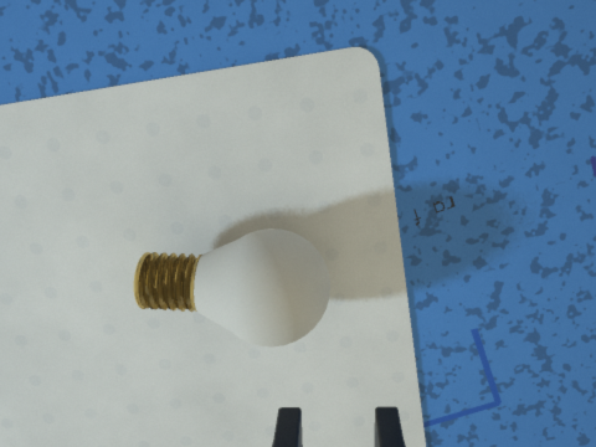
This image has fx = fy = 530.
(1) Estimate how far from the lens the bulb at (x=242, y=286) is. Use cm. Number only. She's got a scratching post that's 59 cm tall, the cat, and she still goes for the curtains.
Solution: 21.1
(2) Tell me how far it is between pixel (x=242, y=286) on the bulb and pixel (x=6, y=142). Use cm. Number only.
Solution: 13.6
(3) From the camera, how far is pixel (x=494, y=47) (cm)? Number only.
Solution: 22.3
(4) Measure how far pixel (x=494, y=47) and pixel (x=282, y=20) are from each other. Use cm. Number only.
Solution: 9.3
